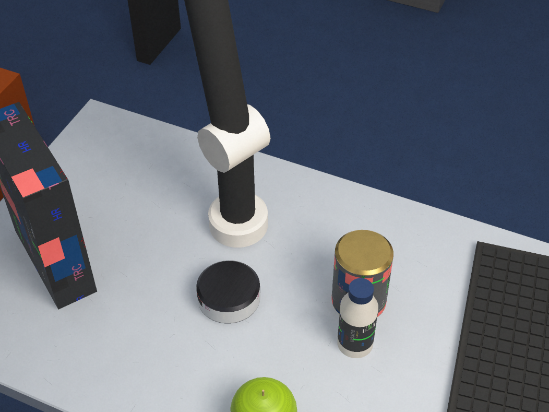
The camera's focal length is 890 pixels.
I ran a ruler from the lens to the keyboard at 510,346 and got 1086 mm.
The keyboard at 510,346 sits 1086 mm from the camera.
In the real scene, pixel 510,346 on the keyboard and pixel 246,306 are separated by 327 mm, point to point.
